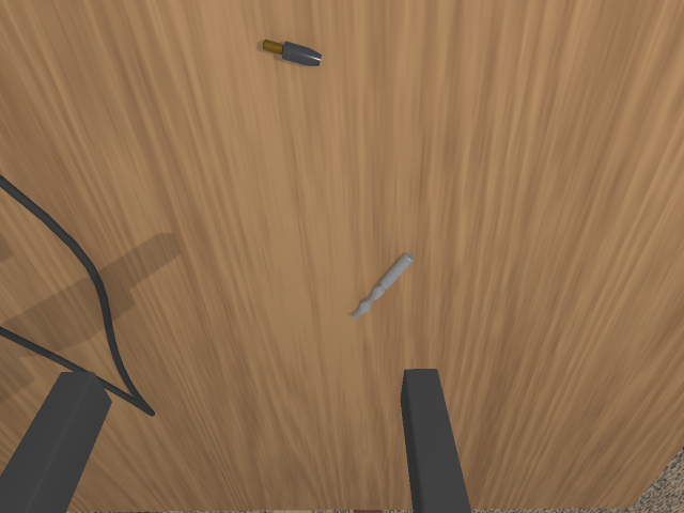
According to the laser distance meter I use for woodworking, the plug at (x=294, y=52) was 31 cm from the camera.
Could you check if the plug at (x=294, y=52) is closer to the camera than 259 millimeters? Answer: no
